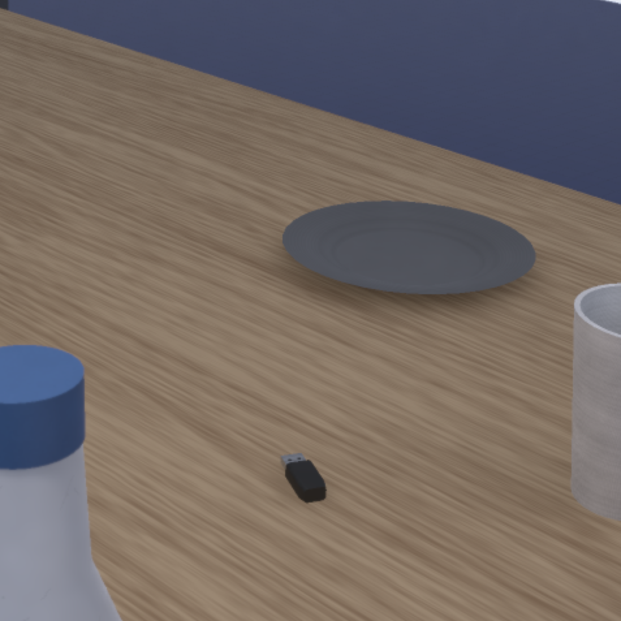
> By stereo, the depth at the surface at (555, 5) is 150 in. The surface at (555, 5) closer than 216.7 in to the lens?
Yes.
